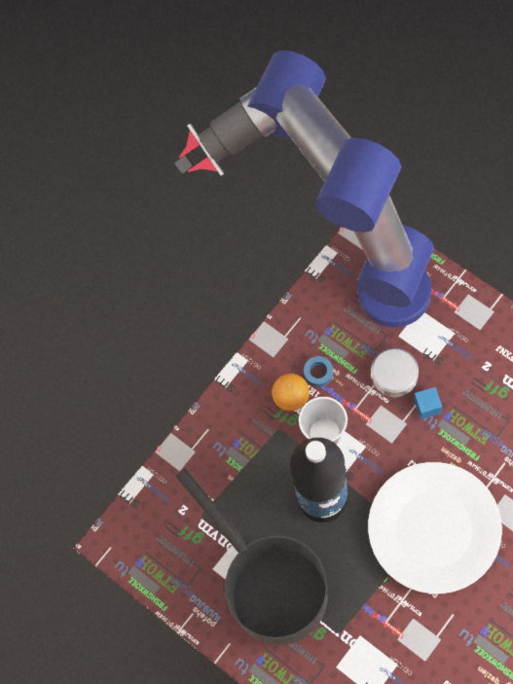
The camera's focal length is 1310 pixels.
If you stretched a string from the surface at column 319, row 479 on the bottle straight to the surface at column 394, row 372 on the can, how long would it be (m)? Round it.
~0.4 metres
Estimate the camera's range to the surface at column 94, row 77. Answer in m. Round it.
~3.6 metres
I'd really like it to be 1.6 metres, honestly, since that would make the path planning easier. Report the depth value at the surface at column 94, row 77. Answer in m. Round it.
~3.6 metres
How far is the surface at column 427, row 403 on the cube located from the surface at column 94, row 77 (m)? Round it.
~1.7 metres
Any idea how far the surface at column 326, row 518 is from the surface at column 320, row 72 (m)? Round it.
~0.8 metres
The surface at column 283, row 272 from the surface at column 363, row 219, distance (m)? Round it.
~1.3 metres
